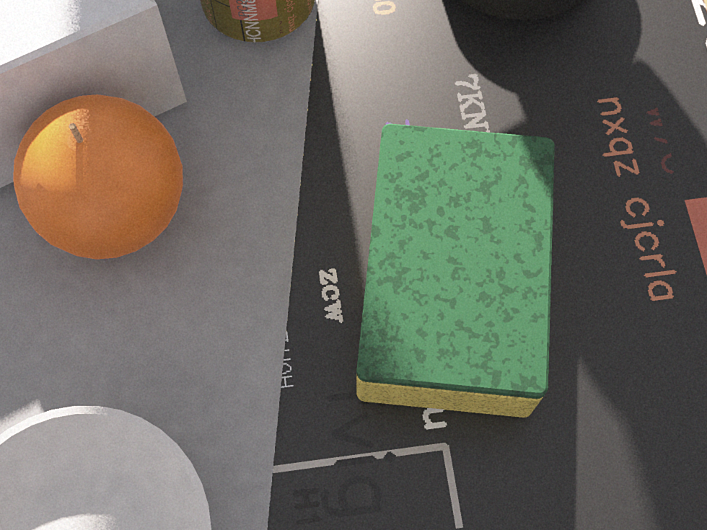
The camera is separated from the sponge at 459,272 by 357 mm.
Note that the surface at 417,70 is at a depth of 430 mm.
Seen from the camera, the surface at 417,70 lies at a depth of 430 mm.
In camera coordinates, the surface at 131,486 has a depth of 356 mm.
